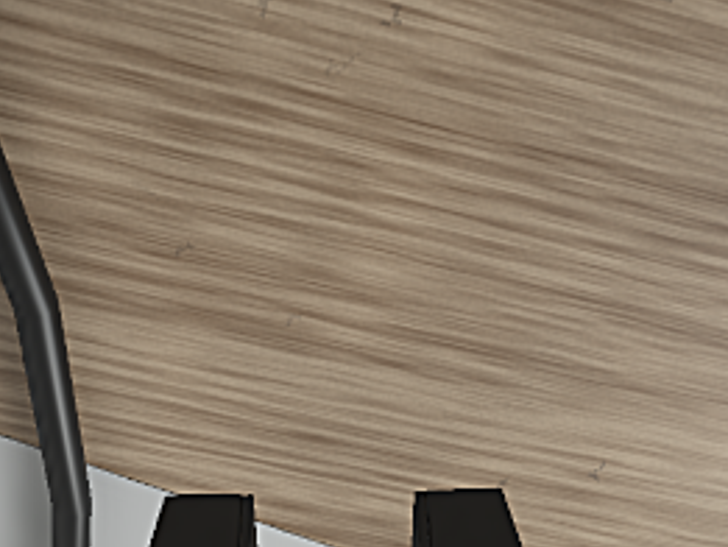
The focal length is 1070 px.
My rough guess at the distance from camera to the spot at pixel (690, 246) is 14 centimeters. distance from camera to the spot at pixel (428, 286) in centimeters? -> about 15 centimeters
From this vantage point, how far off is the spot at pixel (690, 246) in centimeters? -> about 15 centimeters
